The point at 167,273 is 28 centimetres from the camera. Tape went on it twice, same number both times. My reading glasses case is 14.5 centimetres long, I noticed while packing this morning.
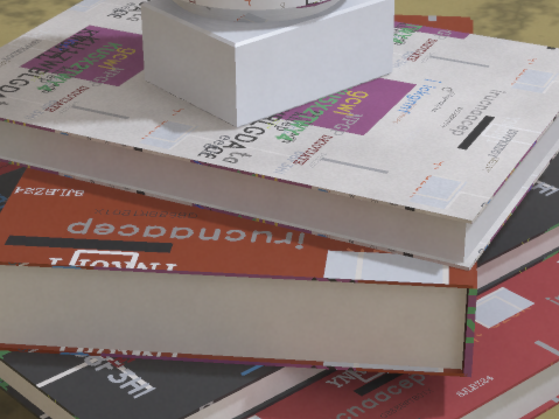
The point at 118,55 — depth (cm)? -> 34.5 centimetres.
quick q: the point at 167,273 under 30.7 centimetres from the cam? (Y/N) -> Y.
